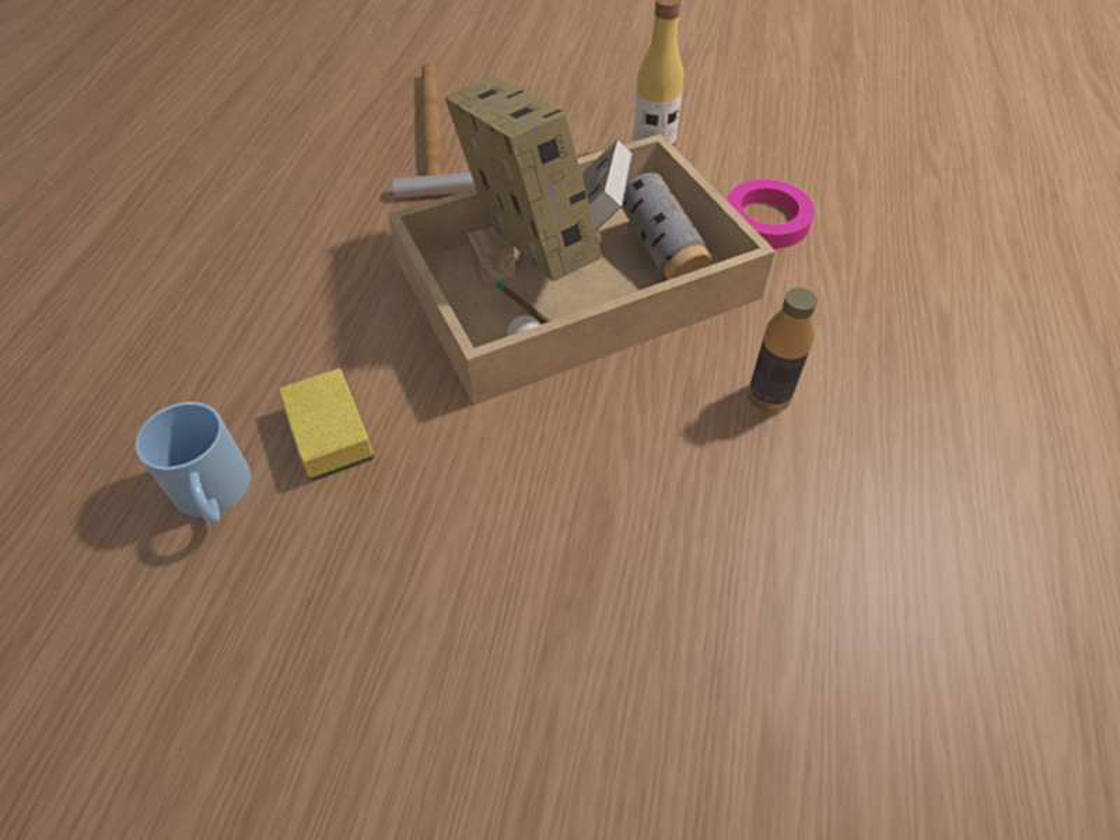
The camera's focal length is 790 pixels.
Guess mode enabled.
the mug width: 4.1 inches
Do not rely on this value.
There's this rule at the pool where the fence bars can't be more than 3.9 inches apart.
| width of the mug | 3.1 inches. |
